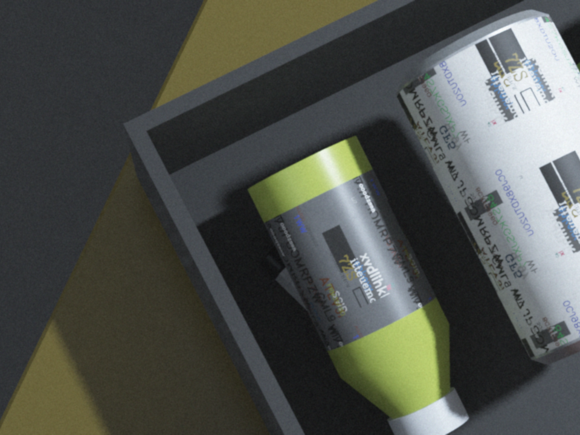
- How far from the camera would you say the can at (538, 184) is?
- Roughly 591 mm
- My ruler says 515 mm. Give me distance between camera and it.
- 515 mm
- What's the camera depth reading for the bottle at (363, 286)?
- Roughly 550 mm
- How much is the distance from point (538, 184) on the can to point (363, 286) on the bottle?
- Roughly 72 mm
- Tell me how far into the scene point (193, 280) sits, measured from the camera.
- Roughly 595 mm
